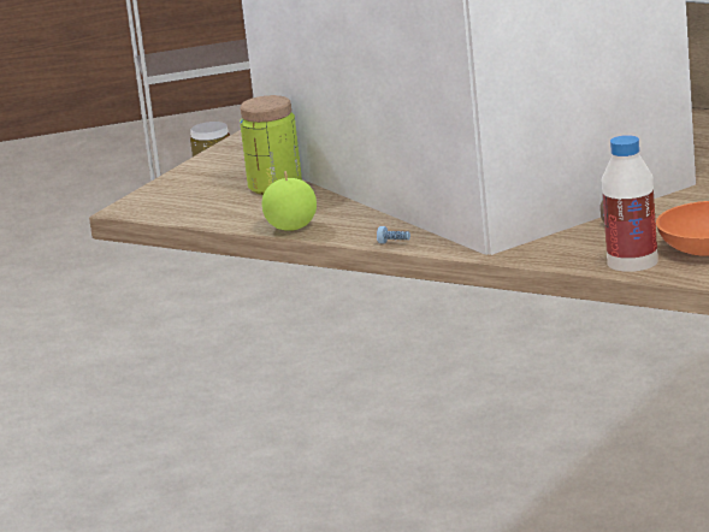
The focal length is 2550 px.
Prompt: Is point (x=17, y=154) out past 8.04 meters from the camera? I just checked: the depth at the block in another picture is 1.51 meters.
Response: no

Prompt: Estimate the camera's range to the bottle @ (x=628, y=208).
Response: around 2.65 meters

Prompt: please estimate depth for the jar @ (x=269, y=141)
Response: around 2.99 meters

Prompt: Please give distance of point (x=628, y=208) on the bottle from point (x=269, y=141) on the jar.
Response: around 0.52 meters

